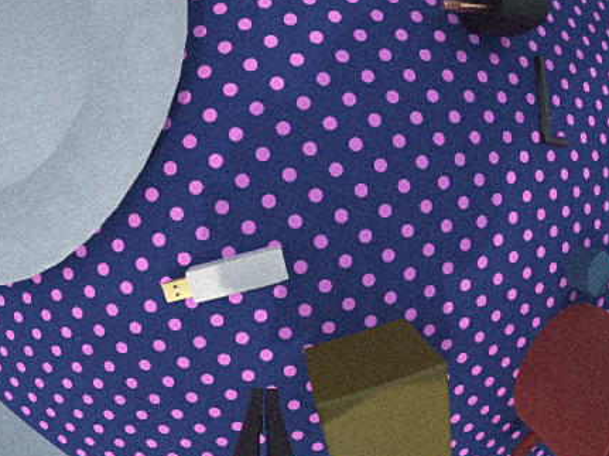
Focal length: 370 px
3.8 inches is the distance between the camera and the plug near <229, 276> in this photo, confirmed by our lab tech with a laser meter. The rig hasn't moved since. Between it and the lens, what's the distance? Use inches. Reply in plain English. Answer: The z-distance from the camera to the plug near <229, 276> is 3.8 inches.
